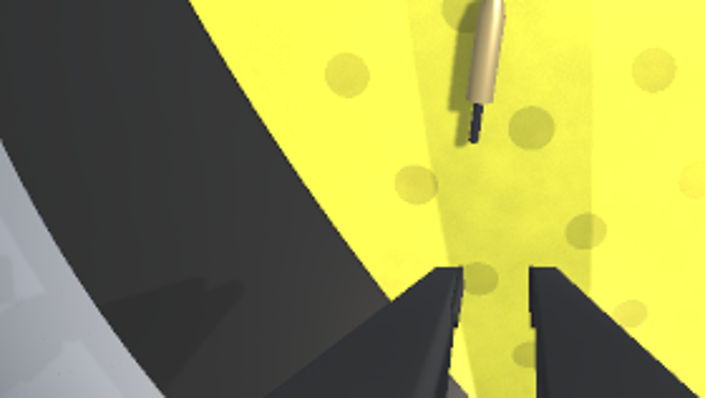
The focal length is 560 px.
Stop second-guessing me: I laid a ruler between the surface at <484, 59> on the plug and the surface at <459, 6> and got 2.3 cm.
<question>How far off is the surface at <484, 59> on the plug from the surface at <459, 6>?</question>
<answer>2.3 cm</answer>
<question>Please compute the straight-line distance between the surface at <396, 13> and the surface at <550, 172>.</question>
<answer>8.9 cm</answer>
